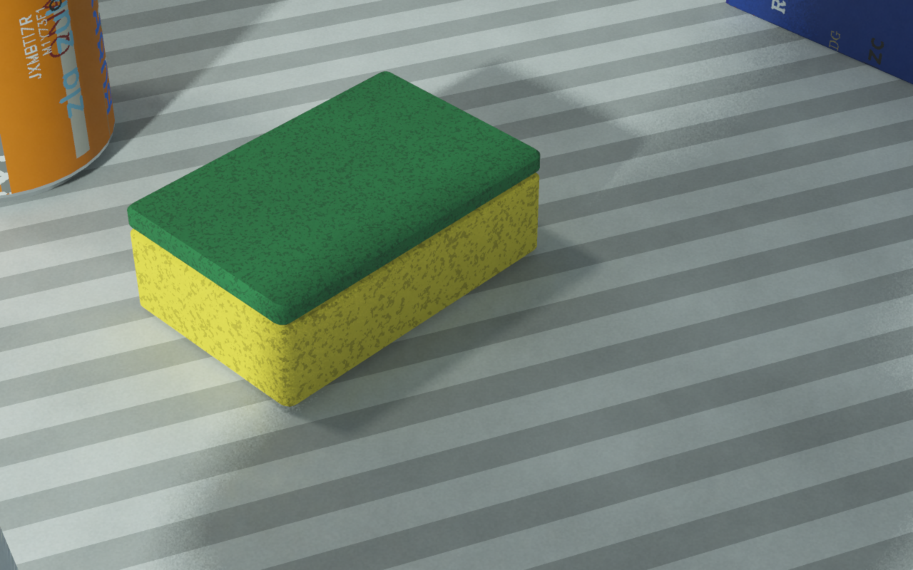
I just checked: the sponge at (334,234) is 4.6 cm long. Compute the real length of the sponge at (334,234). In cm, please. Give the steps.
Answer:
True size ≈ 4.6 cm, as given
Answer: 4.6 cm
